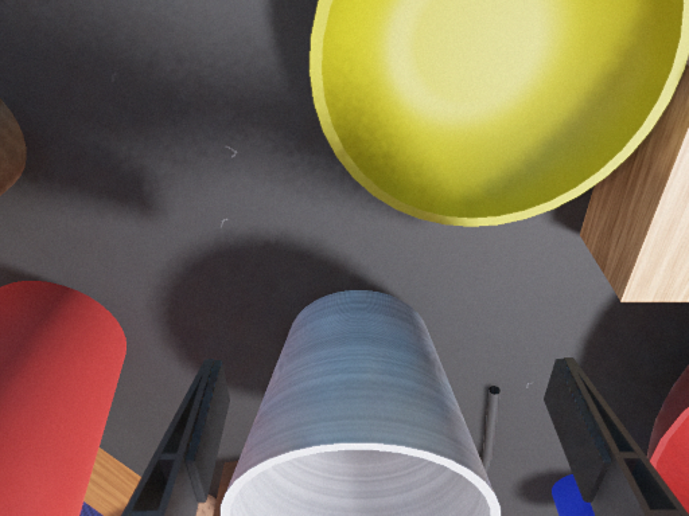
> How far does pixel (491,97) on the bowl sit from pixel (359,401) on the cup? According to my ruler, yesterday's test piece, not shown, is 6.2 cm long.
around 10.3 cm
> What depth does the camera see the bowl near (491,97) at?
around 16.5 cm
